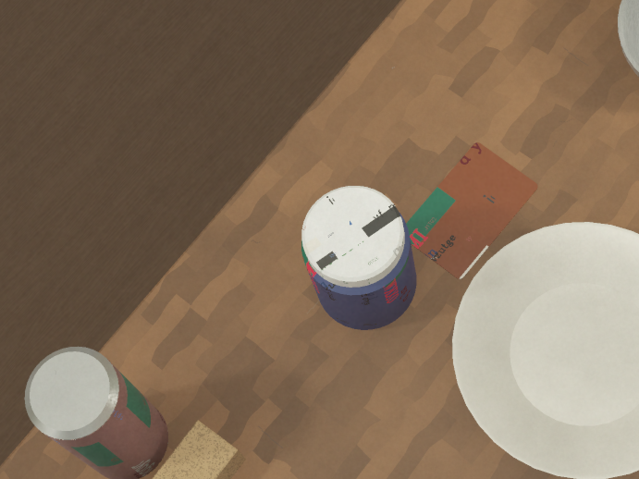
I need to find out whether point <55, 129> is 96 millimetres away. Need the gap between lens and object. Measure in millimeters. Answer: Around 1954 millimetres.
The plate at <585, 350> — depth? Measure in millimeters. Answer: Around 897 millimetres.
